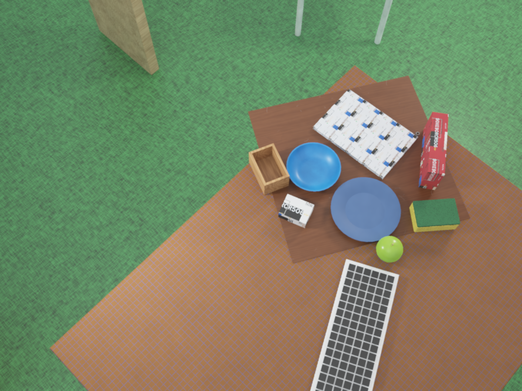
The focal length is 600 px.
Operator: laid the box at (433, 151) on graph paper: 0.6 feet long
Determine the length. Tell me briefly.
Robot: From what you told me, 0.6 feet.
